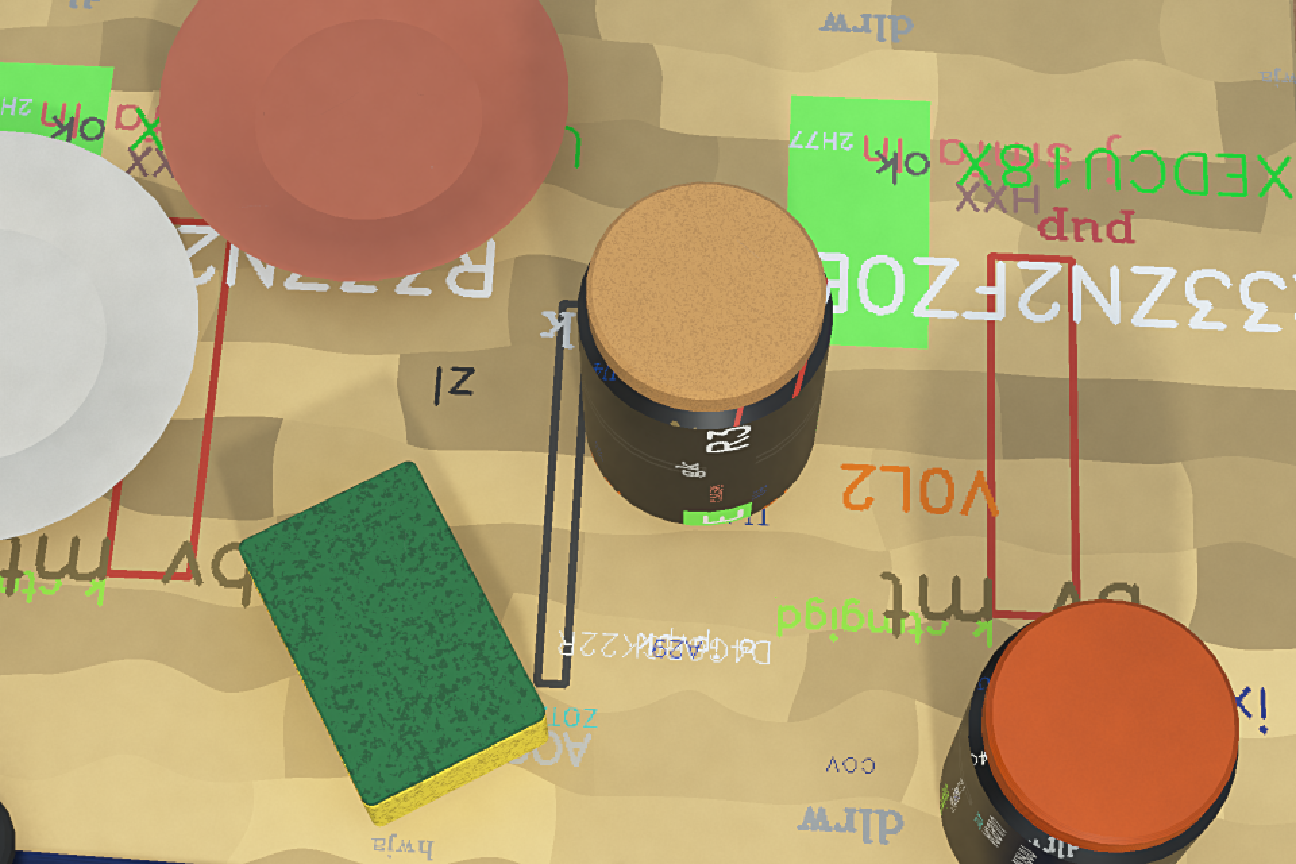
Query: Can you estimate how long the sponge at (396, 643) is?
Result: 11.5 cm.
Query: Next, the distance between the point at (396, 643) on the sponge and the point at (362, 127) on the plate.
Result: 23.1 cm.
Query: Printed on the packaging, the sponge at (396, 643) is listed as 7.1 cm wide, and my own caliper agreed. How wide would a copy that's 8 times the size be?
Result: 56.8 cm.
